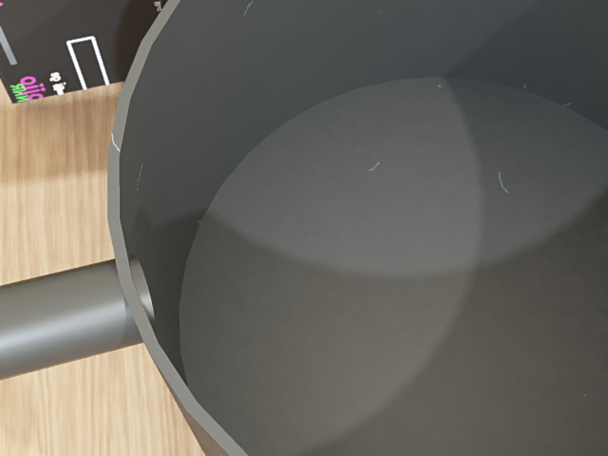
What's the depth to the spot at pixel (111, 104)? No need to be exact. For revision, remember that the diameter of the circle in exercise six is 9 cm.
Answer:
Close to 41 cm.
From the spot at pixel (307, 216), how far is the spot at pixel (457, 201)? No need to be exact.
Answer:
About 5 cm, straight-line.
